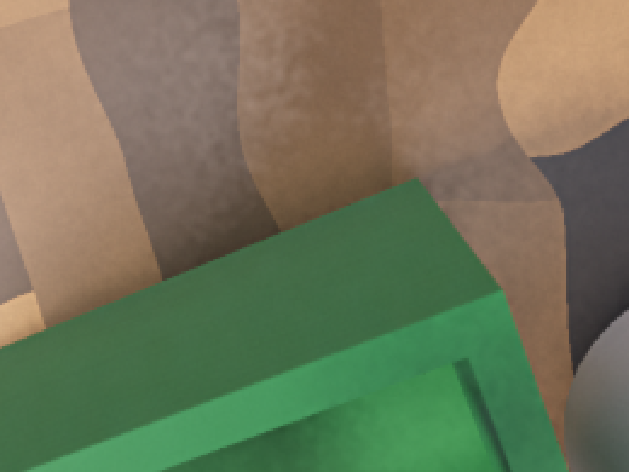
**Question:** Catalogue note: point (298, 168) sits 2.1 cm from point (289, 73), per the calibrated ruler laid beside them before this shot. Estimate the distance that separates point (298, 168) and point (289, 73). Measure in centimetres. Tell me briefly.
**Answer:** It's 2.1 cm.

